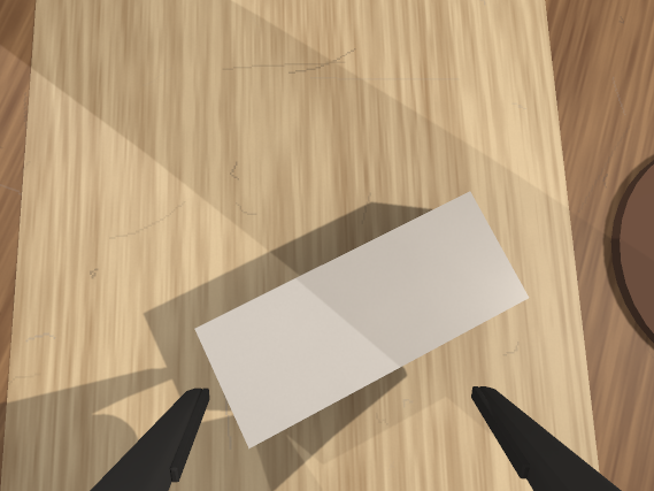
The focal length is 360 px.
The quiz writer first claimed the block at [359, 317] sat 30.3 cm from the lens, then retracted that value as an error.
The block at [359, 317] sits 11.1 cm from the camera.
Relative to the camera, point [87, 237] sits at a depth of 13.5 cm.
